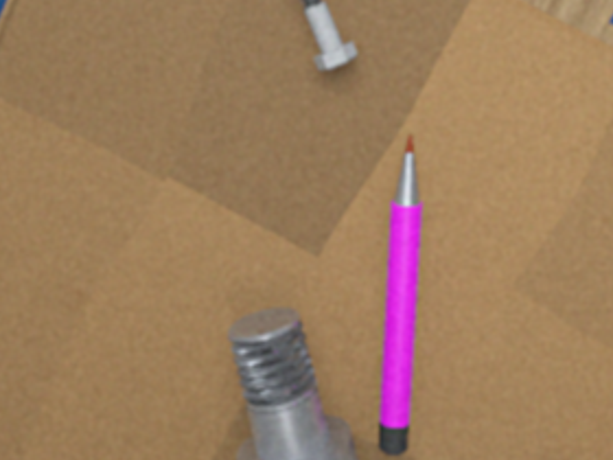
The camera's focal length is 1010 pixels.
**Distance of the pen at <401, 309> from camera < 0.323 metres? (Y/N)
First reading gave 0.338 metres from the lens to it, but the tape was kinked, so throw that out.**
Y

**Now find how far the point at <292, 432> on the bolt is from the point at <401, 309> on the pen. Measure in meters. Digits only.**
0.042

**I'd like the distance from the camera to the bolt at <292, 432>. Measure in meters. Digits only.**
0.263

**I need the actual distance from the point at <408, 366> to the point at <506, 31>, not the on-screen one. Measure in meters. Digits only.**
0.092

